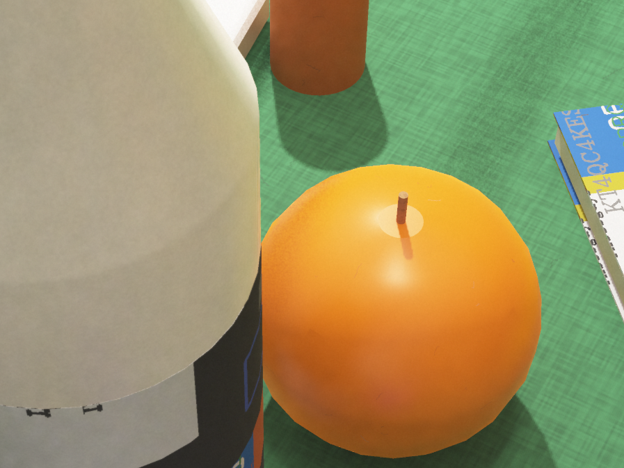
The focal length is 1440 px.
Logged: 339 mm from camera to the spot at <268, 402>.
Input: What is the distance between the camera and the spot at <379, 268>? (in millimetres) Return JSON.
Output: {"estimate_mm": 291}
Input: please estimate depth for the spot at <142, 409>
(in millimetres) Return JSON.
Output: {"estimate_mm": 204}
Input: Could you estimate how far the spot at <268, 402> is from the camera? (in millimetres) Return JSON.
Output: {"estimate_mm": 339}
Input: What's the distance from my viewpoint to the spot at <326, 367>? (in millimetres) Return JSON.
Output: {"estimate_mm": 293}
